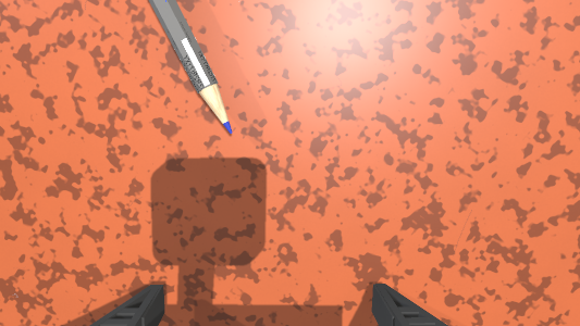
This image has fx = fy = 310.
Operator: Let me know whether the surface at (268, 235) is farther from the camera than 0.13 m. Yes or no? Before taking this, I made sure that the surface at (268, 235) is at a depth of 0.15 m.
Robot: Yes
